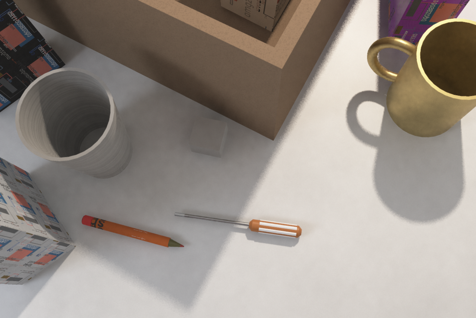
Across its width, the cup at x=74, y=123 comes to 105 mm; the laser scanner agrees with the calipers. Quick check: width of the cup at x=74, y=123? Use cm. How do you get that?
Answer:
Real size = 10.5 cm (given)
No estimate is needed, so the answer is 10.5 cm.
